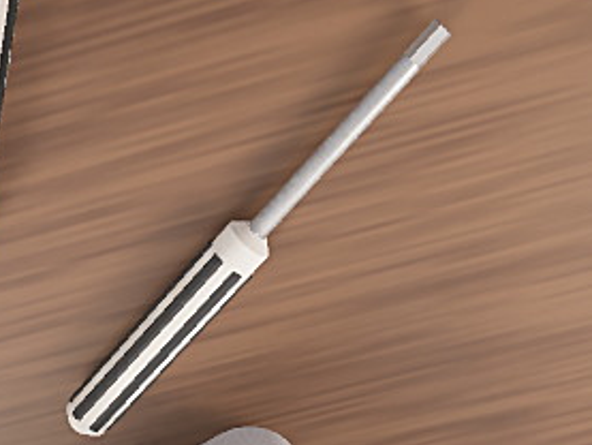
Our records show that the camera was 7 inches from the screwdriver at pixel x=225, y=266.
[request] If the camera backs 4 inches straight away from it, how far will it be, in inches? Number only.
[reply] 11
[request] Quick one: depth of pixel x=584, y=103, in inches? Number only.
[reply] 7.1
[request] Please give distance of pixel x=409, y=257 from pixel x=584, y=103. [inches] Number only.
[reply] 1.9
